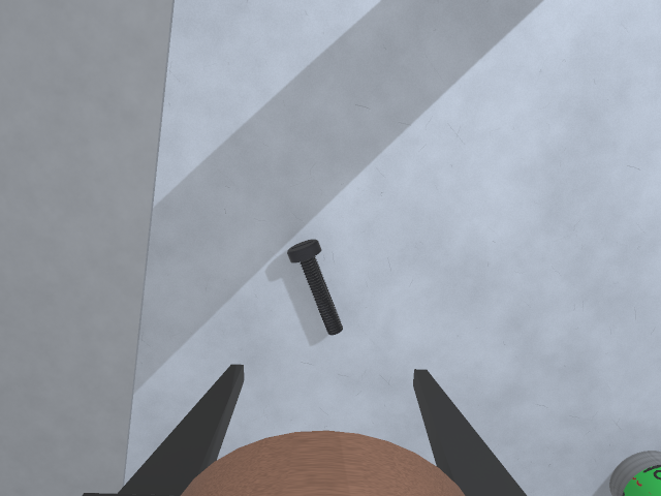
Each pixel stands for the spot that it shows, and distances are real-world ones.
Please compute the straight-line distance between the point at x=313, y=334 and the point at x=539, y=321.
169 millimeters
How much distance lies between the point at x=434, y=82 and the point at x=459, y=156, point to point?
51 millimeters
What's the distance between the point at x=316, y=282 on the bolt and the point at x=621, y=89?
235 millimeters
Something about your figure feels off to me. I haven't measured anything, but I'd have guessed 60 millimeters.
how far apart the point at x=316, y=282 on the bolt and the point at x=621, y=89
235 millimeters
